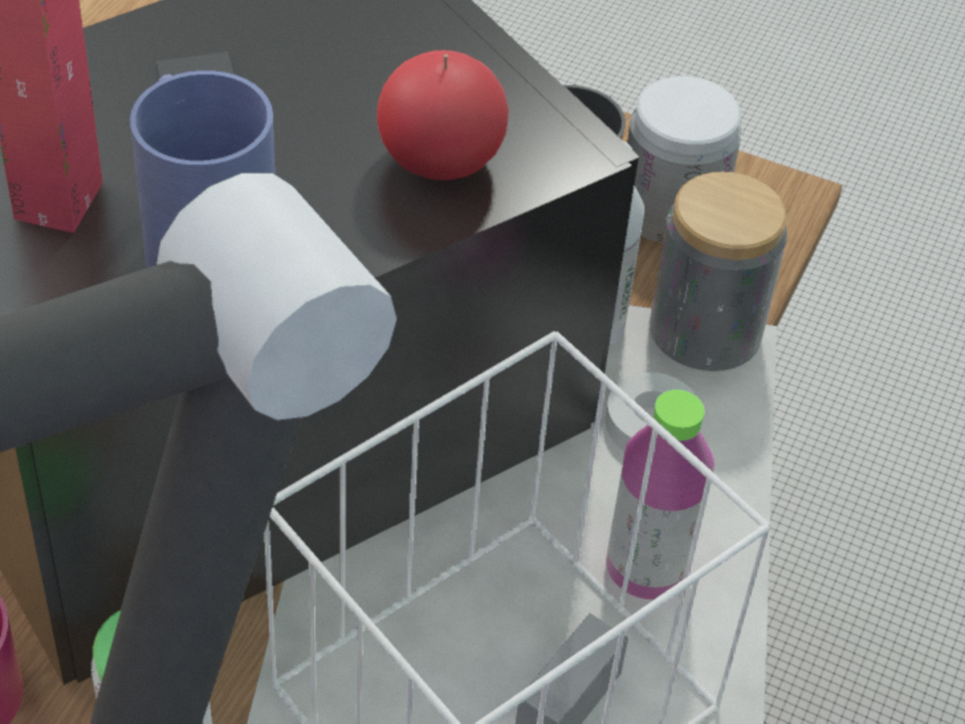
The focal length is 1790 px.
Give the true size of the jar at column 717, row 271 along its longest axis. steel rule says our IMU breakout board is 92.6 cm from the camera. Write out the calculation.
Depth ≈ 131.8 cm
Opposite edges: (698, 369), (737, 174)
Size in the image = √((737 − 698)² + (369 − 174)²) = 199 px
Real size = depth × size in the image ÷ focal length = 131.8 × 199 ÷ 1790 = 14.7 cm
